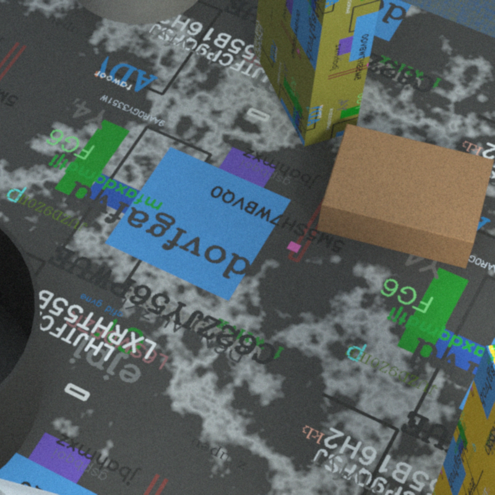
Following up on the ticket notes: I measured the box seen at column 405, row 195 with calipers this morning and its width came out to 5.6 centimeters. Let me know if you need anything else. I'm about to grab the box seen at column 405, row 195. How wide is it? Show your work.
Physical size ≈ 5.6 cm, as given
Answer: 5.6 cm
